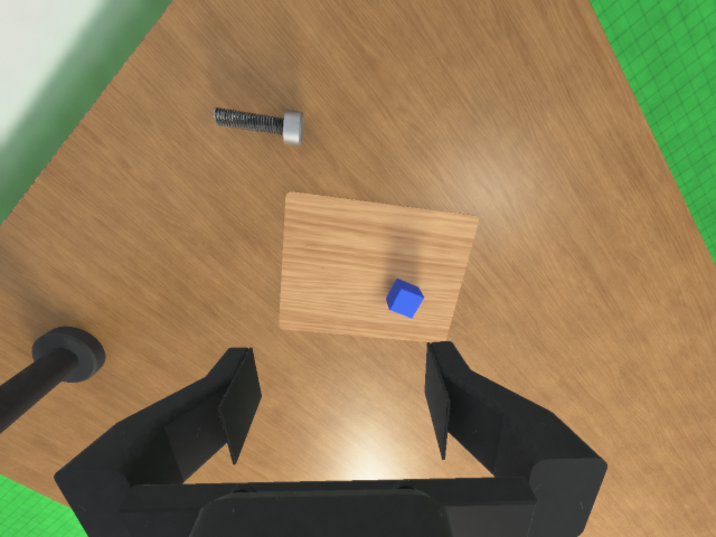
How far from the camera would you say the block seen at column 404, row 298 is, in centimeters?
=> Roughly 43.7 cm
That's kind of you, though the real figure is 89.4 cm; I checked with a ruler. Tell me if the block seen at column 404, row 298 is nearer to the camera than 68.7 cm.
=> No
